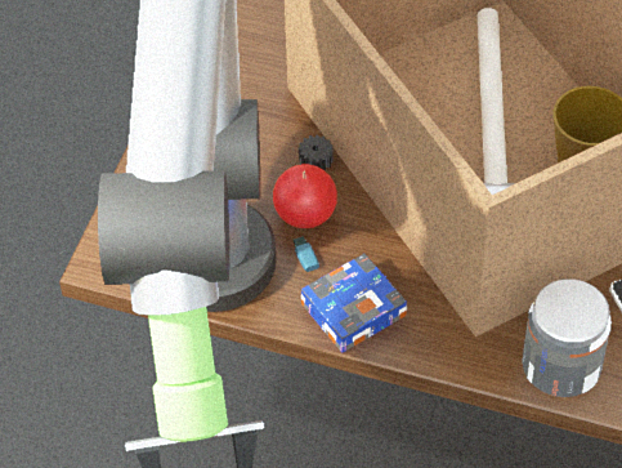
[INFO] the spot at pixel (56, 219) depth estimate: 2.8 metres
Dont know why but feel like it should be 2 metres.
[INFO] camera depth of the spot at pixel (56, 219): 2.8 metres
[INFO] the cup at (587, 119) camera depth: 2.02 metres
